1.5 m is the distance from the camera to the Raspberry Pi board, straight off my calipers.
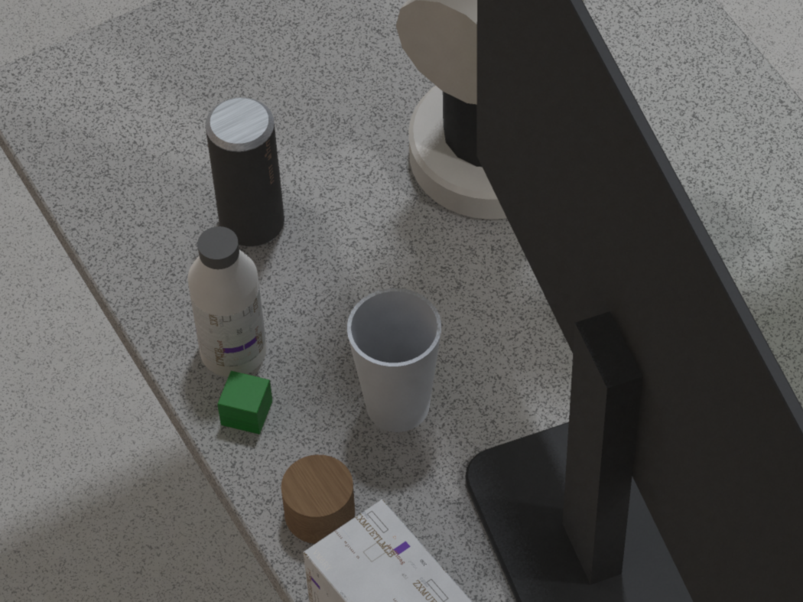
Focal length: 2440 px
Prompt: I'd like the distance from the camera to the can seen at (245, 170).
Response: About 1.89 m.

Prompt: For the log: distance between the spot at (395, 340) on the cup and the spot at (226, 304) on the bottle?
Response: About 0.13 m.

